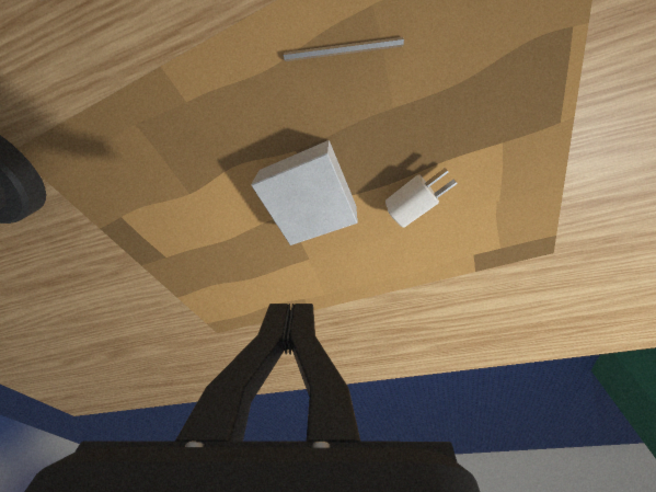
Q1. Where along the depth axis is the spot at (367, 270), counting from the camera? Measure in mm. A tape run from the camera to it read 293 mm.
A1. 293 mm.

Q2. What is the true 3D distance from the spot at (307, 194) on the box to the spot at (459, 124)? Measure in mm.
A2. 124 mm.

